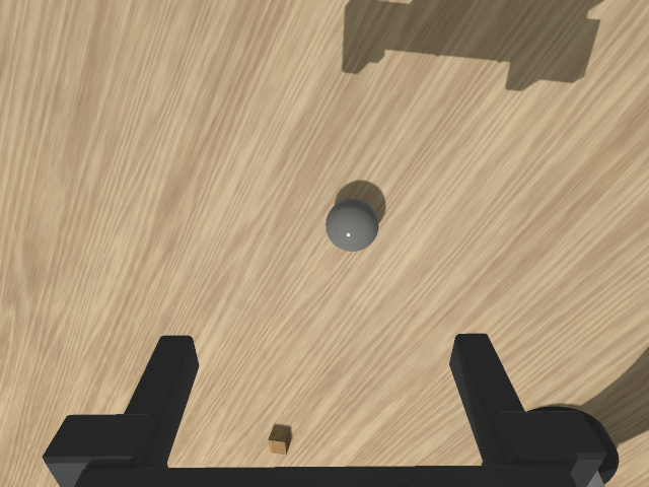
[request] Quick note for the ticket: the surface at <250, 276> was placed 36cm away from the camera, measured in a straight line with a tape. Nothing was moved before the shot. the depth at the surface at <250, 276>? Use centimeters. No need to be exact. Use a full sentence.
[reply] In camera coordinates, the surface at <250, 276> has a depth of 36cm.
